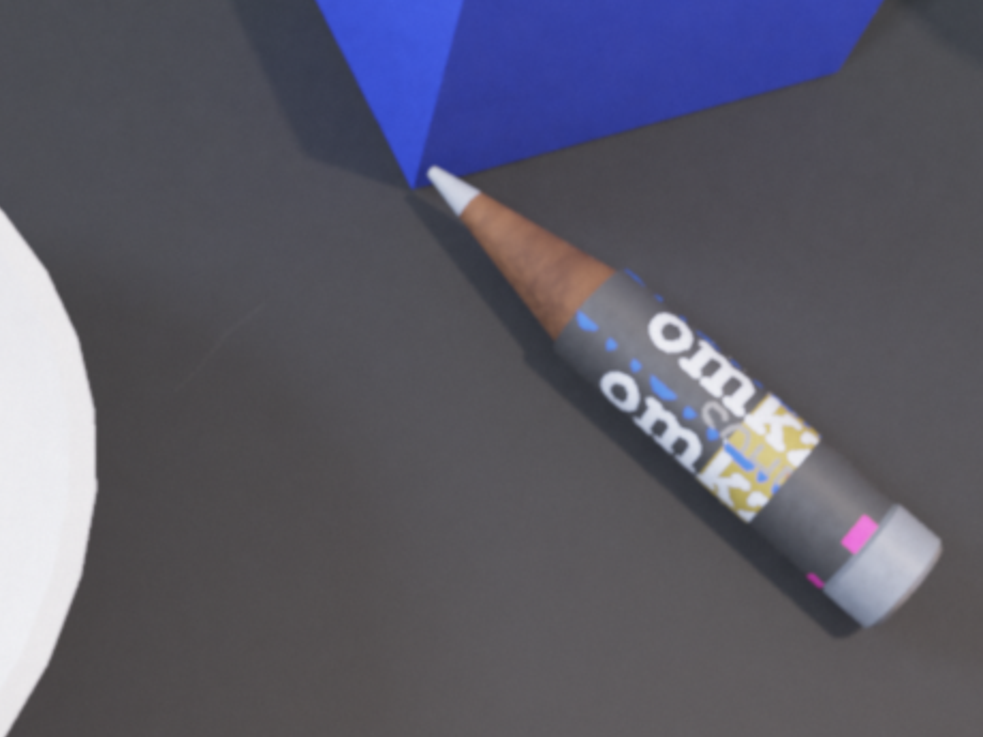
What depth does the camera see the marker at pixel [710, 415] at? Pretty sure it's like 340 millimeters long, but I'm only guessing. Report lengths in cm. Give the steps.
Actual size ≈ 10.2 cm
Opposite edges: (430, 171), (911, 591)
Size in the image = √((911 − 430)² + (591 − 171)²) = 639 px
Focal length ≈ 1440 px
Depth = focal length × actual size / size in the image = 1440 × 10.2 / 639 = 23.0 cm
